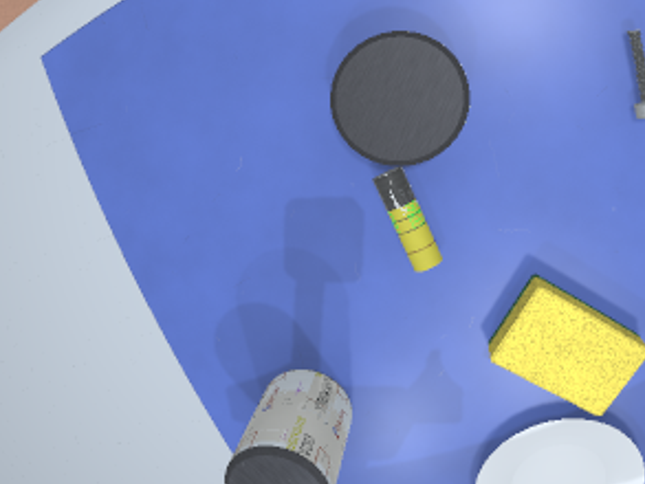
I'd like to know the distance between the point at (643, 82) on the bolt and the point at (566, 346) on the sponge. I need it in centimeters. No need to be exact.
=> 19 cm
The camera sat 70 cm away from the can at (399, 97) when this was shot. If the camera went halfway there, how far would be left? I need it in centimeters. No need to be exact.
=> 35 cm
